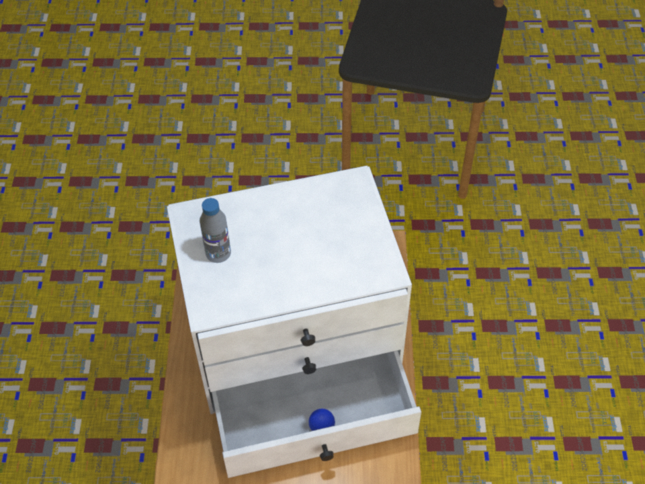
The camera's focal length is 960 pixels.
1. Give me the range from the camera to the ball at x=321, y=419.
187 cm
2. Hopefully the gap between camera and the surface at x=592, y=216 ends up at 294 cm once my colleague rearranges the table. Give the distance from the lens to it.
300 cm
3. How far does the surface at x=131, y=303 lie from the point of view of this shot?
283 cm
